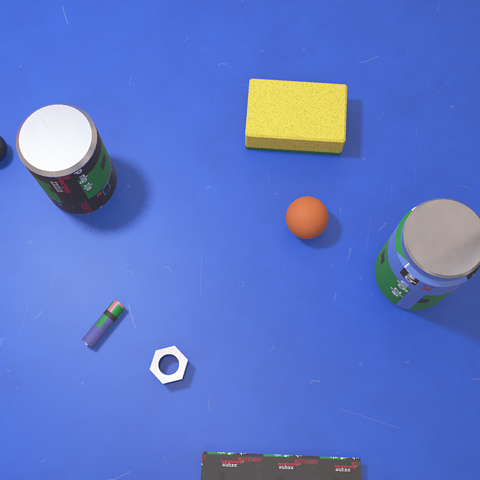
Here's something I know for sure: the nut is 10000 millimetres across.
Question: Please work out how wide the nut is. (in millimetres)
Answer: About 39 millimetres, going by the photo. Is 10000 millimetres a typo?

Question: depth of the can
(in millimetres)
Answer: 625 millimetres

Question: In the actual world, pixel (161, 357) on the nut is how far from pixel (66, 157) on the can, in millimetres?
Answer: 206 millimetres

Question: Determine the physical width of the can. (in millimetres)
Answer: 72 millimetres

